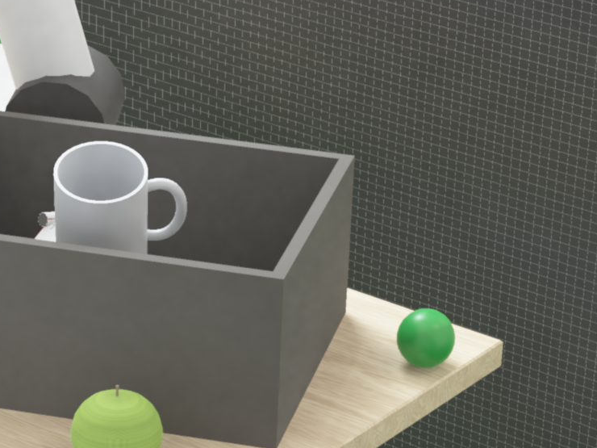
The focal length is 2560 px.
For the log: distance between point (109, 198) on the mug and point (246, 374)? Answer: 0.8 ft
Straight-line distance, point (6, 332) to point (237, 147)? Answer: 1.1 ft
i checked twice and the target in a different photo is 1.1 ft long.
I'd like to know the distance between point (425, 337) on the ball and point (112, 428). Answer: 1.2 ft
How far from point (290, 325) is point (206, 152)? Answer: 1 ft
